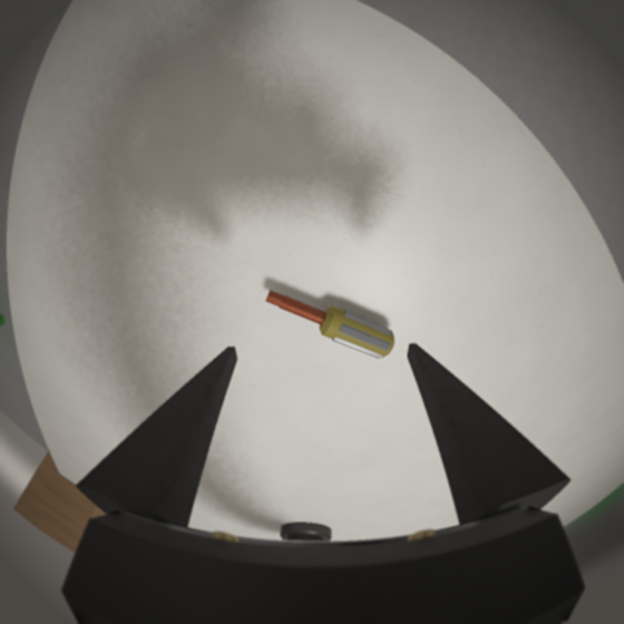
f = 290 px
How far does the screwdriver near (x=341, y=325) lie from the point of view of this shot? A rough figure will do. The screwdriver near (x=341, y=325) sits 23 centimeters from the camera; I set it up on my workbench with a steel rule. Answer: 23 centimeters
